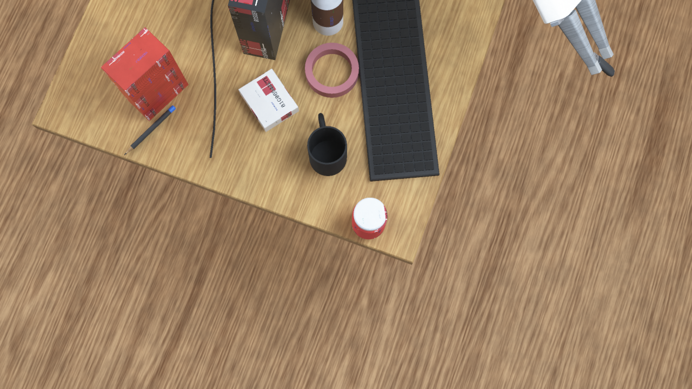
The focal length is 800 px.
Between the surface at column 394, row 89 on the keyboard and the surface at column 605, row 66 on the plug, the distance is 18 in.
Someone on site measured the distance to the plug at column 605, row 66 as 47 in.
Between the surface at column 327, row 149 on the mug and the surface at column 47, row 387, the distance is 46 in.
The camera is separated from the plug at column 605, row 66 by 47 in.
